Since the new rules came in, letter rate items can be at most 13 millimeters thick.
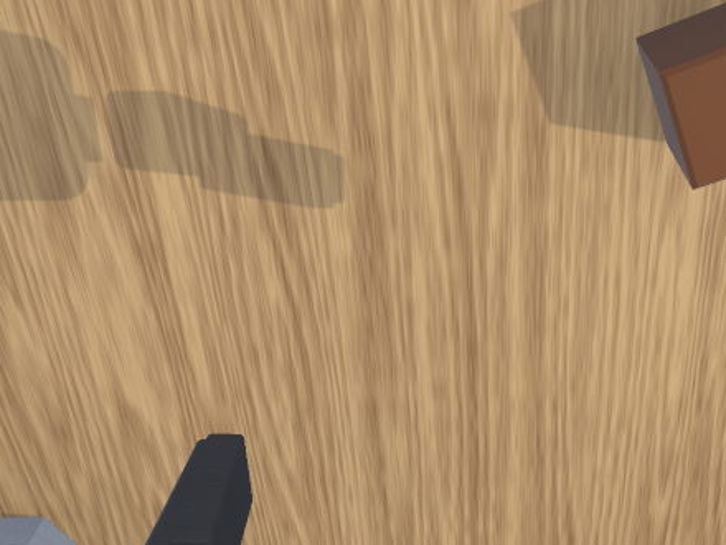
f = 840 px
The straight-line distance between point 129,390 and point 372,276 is 81 millimeters.
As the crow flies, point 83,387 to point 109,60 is 99 millimeters.
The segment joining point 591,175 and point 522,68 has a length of 32 millimeters.
